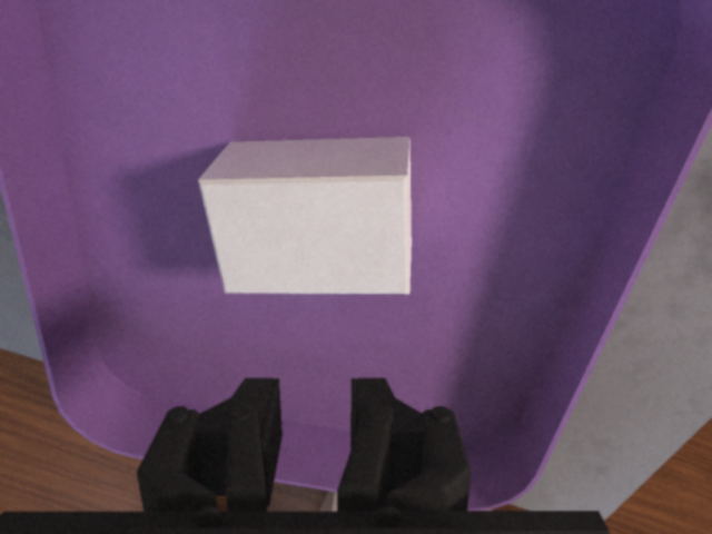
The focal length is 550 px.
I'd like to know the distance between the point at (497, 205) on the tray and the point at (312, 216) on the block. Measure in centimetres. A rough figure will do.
Roughly 8cm in a straight line.
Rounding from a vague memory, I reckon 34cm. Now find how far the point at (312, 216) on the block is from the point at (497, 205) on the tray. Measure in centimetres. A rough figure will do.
My estimate is 8cm.
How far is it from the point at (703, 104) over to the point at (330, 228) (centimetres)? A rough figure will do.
Roughly 12cm.
